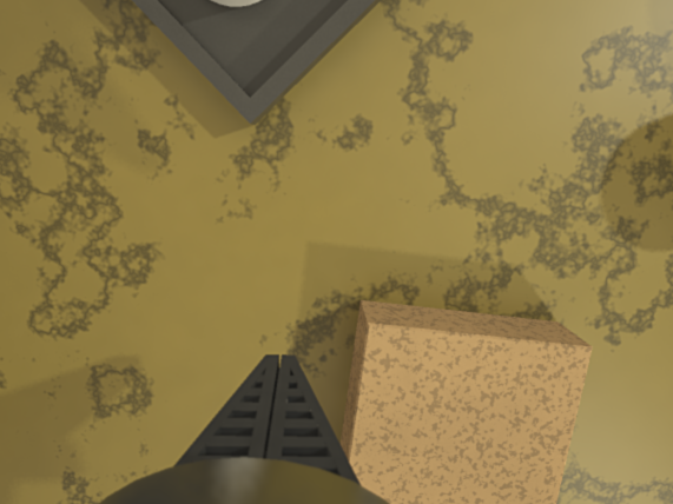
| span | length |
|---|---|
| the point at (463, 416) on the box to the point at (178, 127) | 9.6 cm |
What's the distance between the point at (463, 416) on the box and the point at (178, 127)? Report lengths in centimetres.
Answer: 9.6 cm
